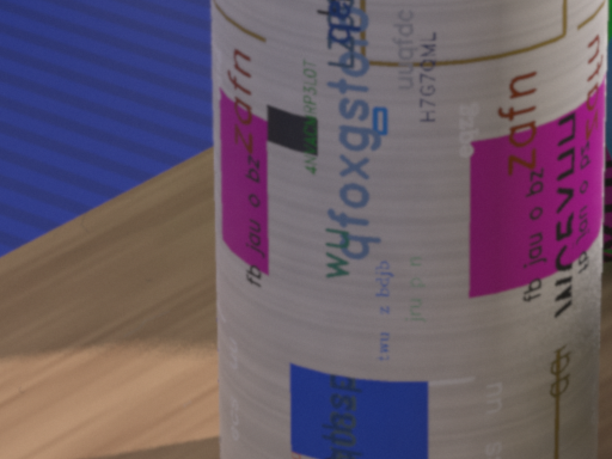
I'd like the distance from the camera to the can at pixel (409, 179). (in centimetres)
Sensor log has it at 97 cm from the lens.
97 cm

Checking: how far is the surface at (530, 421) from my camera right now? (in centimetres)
100.8 cm

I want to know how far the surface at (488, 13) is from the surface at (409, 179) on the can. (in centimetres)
4.3 cm

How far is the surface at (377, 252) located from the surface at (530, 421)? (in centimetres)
6.1 cm

